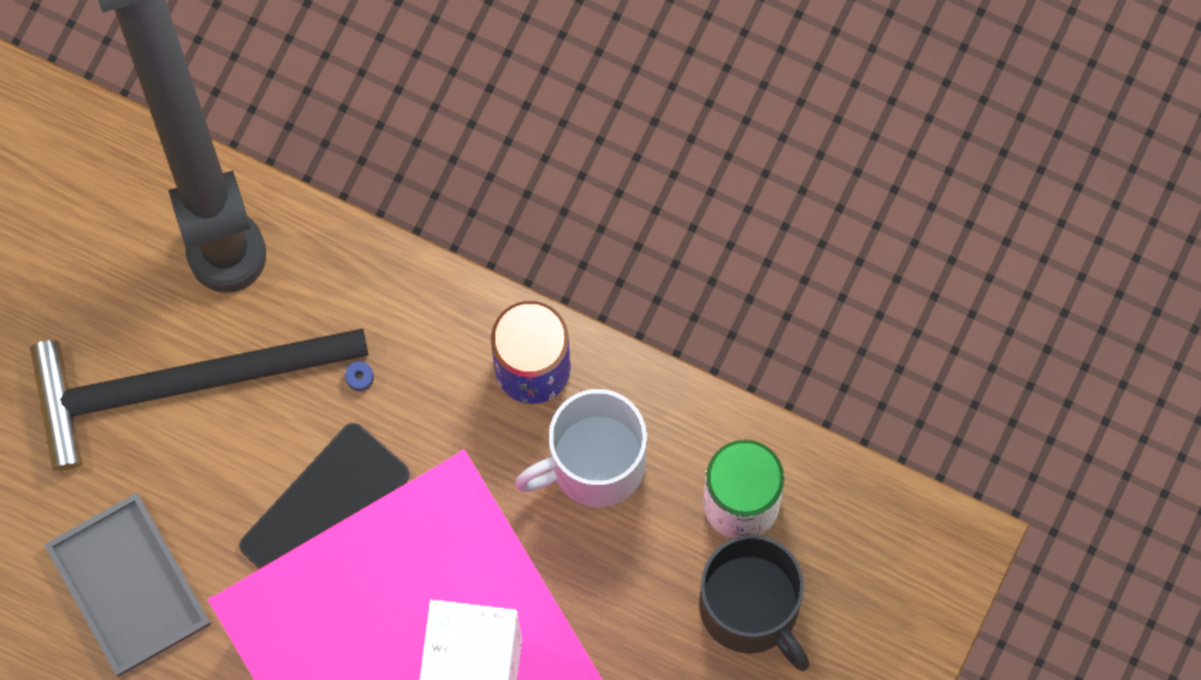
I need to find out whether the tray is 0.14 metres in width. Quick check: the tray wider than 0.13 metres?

No.

